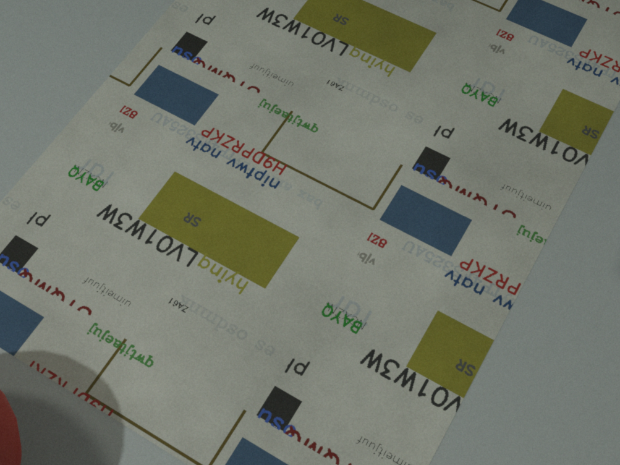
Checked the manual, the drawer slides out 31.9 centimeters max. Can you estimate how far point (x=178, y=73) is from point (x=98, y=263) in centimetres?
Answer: 10.3cm.
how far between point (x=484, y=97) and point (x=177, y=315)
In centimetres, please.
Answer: 17.3cm.
